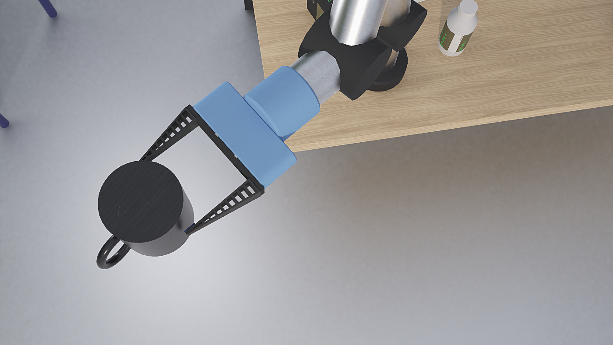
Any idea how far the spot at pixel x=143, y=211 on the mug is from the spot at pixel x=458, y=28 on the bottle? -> Roughly 67.1 centimeters in a straight line.
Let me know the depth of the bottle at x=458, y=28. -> About 110 centimeters from the camera.
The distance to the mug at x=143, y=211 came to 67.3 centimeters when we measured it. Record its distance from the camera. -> From what you told me, 67.3 centimeters.
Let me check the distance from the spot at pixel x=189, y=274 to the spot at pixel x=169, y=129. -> It comes to 108.2 centimeters.
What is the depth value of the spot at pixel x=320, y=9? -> 114.8 centimeters.
